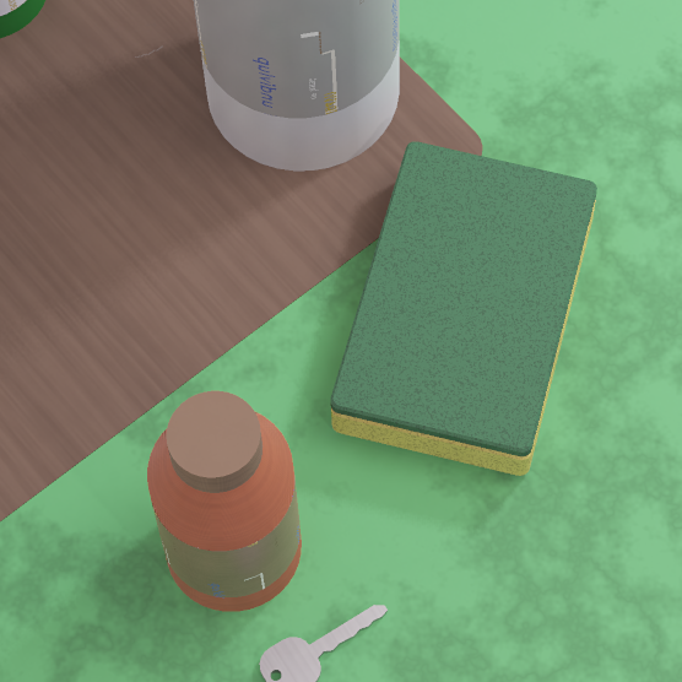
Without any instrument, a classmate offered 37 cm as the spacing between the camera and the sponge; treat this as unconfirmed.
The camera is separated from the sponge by 86 cm.
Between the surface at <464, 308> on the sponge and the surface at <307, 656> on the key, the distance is 14 cm.
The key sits 82 cm from the camera.
